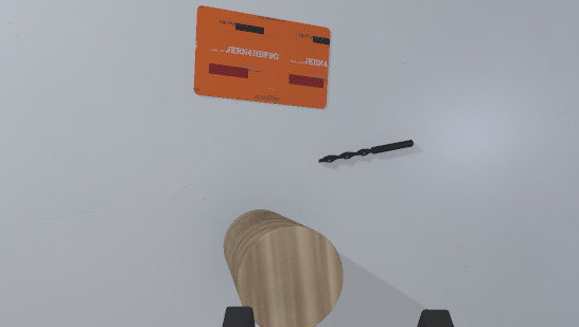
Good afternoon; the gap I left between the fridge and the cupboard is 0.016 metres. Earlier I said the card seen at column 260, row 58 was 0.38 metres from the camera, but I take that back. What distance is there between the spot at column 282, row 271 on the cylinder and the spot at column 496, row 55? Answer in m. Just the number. 0.248
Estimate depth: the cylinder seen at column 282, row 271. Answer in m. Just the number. 0.157
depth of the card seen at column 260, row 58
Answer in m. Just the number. 0.245
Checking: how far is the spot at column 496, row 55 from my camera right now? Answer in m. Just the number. 0.291
